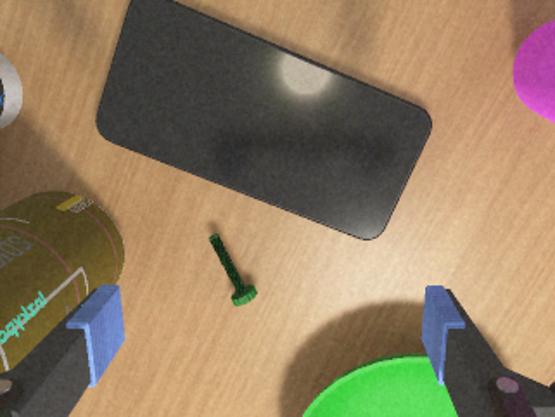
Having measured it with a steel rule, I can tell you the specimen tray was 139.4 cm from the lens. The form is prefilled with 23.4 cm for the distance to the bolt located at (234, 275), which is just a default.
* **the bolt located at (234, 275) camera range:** 27 cm
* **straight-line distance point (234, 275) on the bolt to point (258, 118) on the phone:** 8.6 cm
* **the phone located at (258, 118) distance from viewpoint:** 24.4 cm
